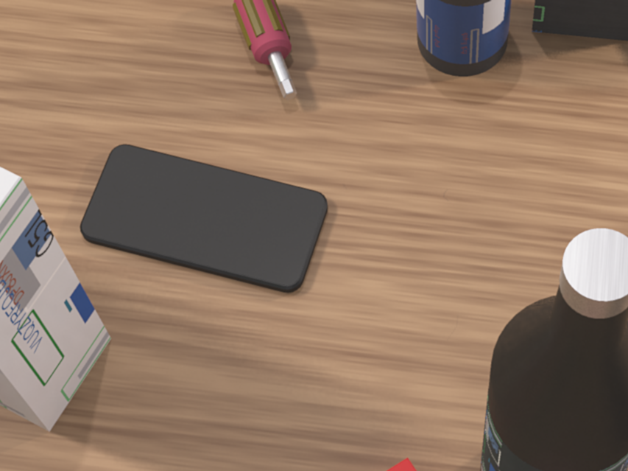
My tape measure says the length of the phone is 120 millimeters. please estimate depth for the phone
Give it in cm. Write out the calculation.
Physical size = 12.0 cm (as stated)
Edge pixels: (95, 189), (315, 245)
Apparent size = √((315 − 95)² + (245 − 189)²) = 227 px
Focal length ≈ 1440 px
Depth = focal length × physical size / apparent size = 1440 × 12.0 / 227 = 76.1 cm
